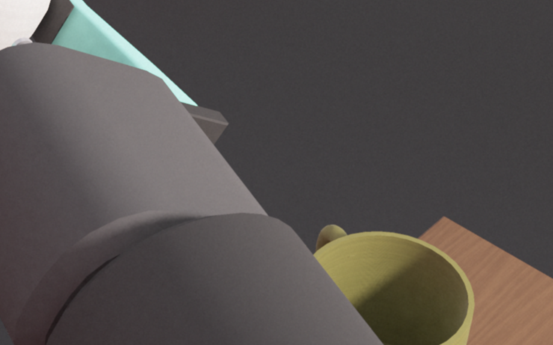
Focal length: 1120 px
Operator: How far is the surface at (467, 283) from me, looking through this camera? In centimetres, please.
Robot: Depth: 60 cm.
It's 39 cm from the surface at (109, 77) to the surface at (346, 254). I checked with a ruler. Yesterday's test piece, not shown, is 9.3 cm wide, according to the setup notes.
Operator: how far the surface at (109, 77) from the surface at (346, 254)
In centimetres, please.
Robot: I get 39 cm.
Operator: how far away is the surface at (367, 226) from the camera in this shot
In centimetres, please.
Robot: Depth: 165.1 cm.
